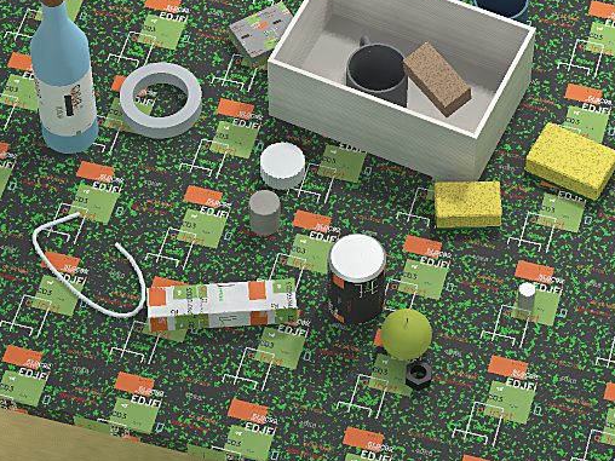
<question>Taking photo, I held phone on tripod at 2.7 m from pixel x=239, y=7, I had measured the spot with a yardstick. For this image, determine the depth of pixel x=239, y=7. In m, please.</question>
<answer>2.7</answer>
